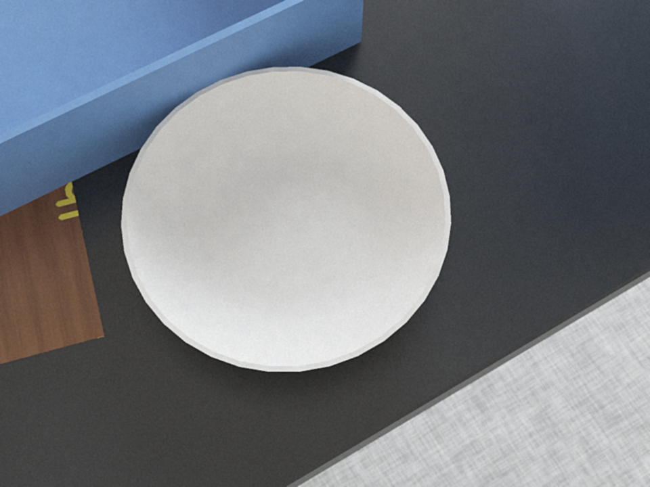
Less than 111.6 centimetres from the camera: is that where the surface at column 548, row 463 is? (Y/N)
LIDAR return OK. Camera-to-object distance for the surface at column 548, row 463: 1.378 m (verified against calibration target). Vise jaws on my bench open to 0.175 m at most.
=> N
